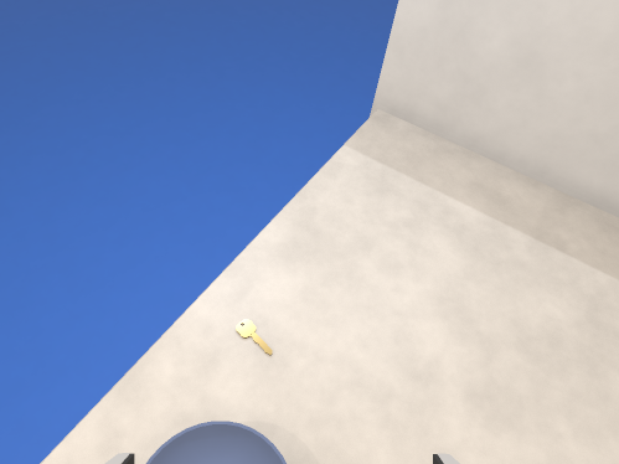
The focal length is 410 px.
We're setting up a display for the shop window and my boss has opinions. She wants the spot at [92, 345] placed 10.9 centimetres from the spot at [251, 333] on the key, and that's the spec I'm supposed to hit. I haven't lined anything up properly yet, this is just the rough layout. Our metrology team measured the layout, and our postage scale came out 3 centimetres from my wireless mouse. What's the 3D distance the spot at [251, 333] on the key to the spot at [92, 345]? around 92 centimetres
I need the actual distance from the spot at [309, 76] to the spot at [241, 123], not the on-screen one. around 48.7 centimetres
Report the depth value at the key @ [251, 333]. around 45.4 centimetres
